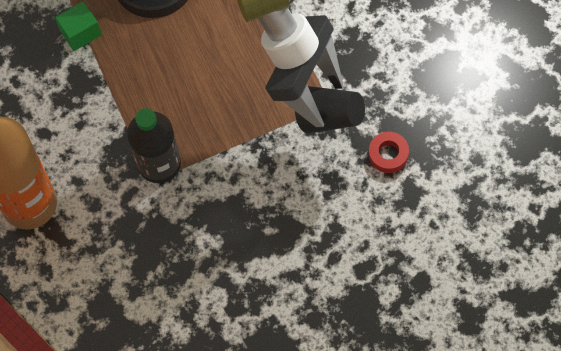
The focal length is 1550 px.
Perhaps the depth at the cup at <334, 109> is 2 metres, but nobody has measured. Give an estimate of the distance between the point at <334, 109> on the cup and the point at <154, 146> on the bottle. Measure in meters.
0.27 metres
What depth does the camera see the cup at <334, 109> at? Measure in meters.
2.3 metres
